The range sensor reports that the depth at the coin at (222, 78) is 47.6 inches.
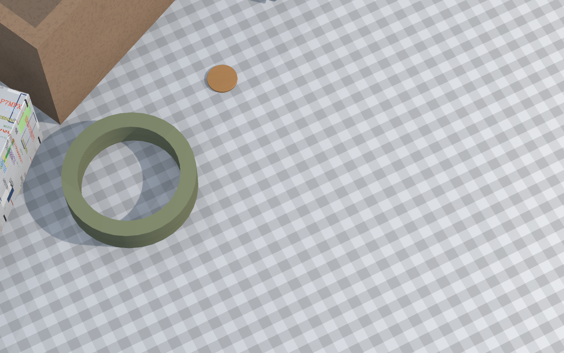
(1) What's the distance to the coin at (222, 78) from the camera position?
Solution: 47.6 inches
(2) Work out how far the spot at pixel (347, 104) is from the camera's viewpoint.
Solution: 47.3 inches
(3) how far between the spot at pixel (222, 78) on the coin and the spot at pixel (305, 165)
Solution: 3.8 inches
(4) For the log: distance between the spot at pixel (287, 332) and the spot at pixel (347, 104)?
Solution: 7.4 inches
